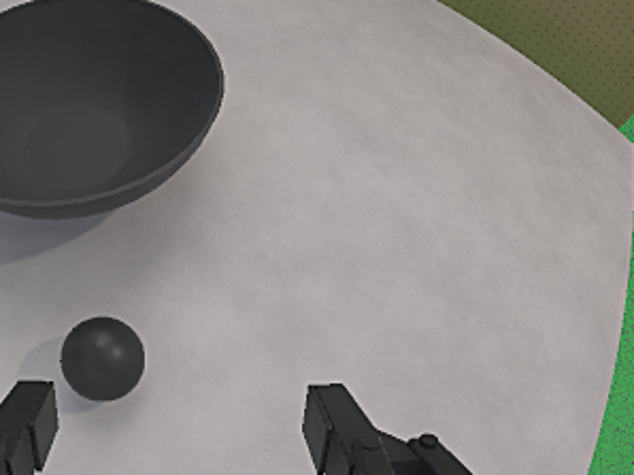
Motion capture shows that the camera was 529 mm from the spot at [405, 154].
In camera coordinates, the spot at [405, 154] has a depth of 529 mm.
